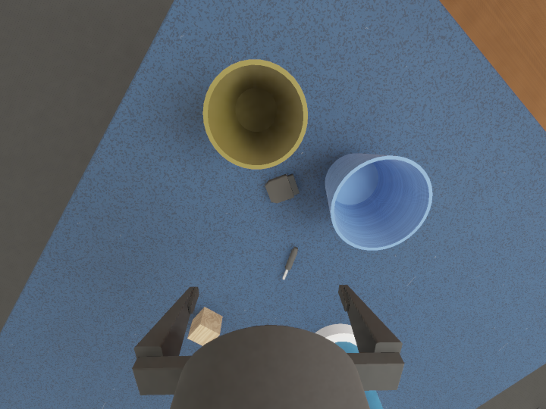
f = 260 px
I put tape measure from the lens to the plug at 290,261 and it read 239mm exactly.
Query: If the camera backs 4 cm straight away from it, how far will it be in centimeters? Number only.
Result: 27.9
